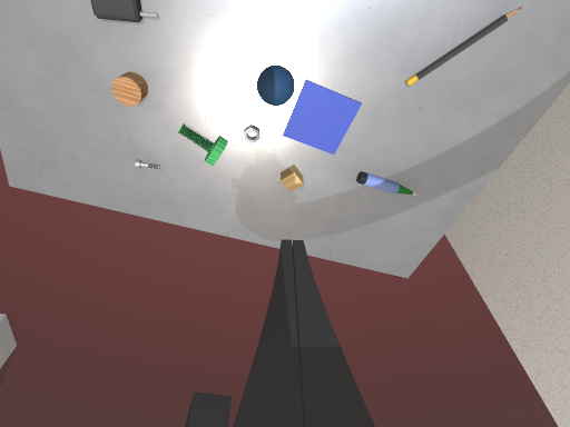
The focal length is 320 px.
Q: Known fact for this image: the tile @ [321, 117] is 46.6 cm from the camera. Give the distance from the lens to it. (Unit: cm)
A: 46.6 cm.
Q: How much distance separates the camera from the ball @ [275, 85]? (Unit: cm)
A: 39.5 cm.
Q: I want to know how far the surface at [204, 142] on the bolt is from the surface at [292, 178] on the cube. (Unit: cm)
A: 14.2 cm.
